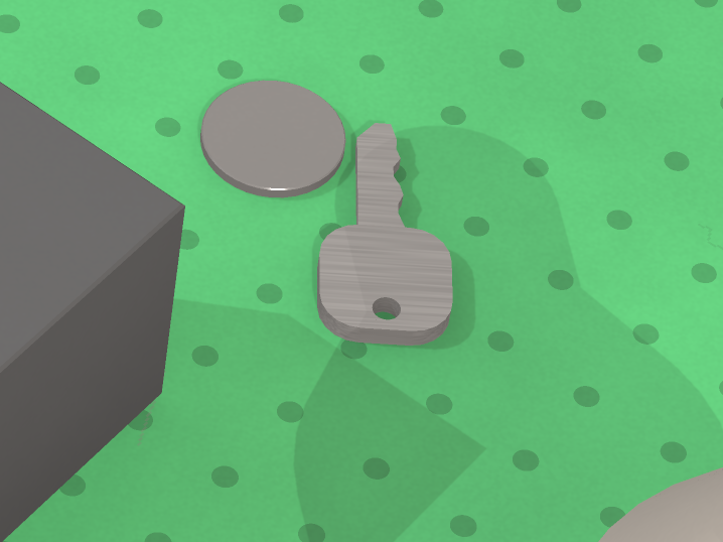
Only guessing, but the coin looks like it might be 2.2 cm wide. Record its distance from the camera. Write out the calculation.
Physical span ≈ 2.1 cm
Edge pixels: (200, 139), (344, 139)
Span in the image = 344 − 200 = 144 px
Focal length ≈ 4920 px
Depth = focal length × physical span ÷ span in the image = 4920 × 2.1 ÷ 144 = 71.8 cm
